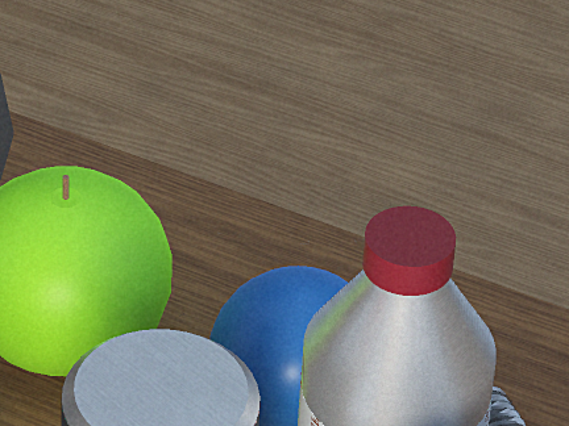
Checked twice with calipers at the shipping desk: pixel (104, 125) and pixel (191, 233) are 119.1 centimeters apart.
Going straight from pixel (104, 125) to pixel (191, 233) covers 119.1 centimeters.
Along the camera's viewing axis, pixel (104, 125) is 256.2 centimeters out.
